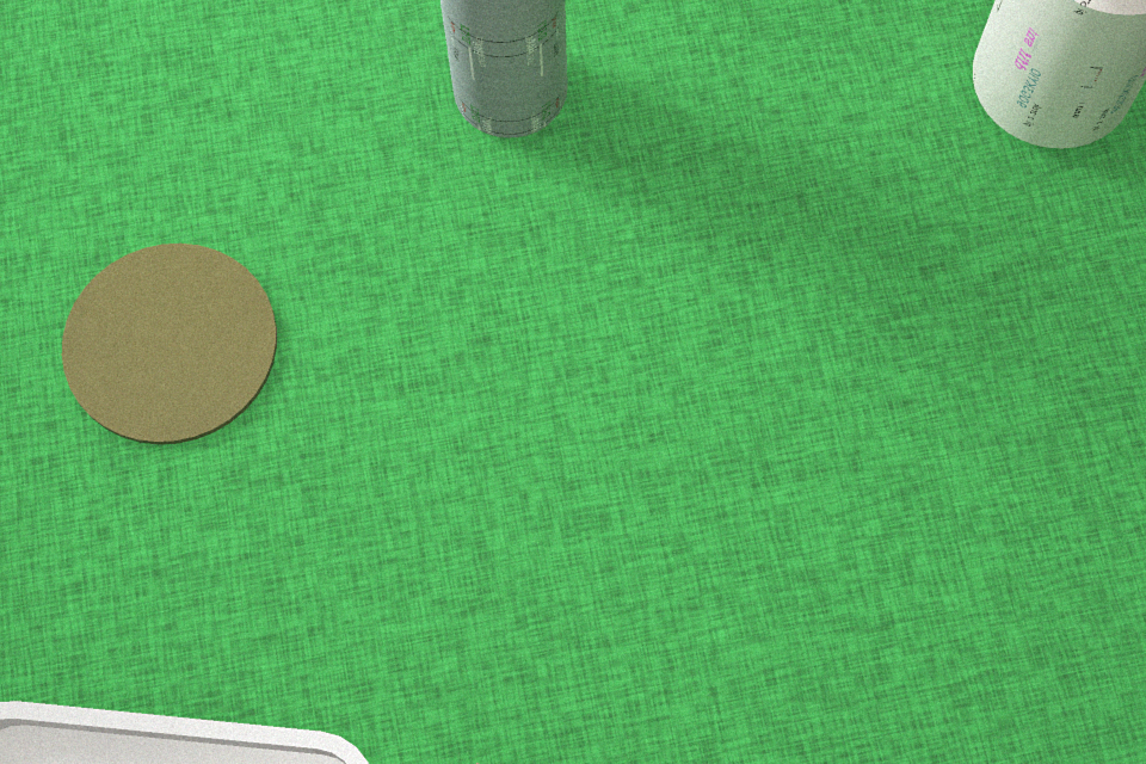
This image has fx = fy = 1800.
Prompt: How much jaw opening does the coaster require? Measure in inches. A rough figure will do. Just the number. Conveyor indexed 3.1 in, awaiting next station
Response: 4

